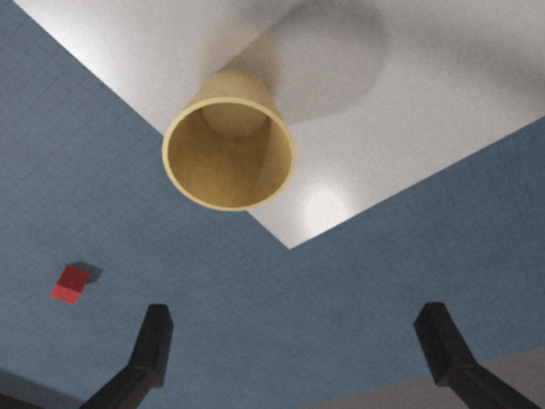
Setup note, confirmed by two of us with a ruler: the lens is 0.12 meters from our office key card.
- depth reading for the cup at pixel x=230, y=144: 0.292 meters
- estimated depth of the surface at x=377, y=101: 0.289 meters
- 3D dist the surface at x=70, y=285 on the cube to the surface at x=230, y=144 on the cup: 0.273 meters
